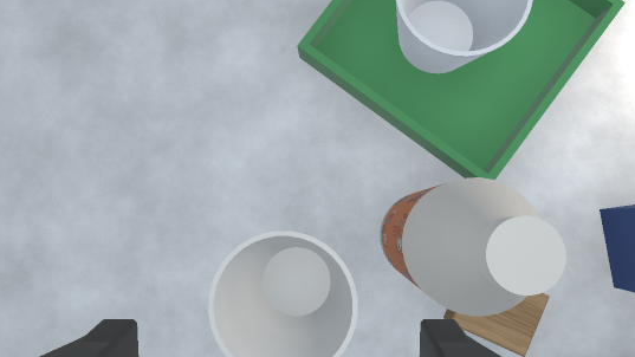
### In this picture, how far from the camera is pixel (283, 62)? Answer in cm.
40.5 centimeters

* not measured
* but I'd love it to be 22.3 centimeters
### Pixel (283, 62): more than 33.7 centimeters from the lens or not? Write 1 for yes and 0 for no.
1

